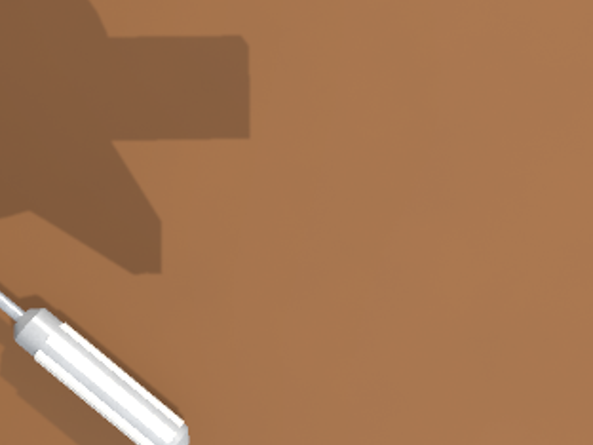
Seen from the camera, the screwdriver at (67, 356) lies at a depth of 23 centimeters.
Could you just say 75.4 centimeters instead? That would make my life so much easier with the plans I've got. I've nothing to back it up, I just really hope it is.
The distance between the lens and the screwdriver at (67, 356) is 23 centimeters.
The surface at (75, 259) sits 24.3 centimeters from the camera.
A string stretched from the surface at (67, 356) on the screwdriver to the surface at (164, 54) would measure 9.1 centimeters.
